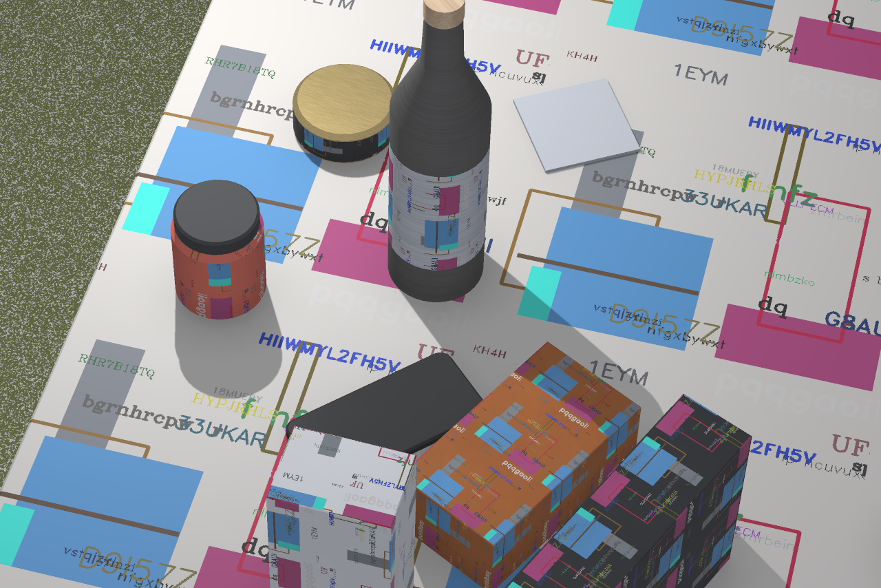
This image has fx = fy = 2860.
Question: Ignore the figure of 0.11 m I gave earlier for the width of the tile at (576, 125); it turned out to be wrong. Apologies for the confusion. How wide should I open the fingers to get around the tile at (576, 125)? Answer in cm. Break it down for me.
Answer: Distance from the camera ≈ 235.7 cm
Edge pixels: (528, 136), (623, 114)
Size in the image = √((623 − 528)² + (136 − 114)²) = 98 px
True size = distance from the camera × size in the image / focal length = 235.7 × 98 / 2860 = 8.1 cm
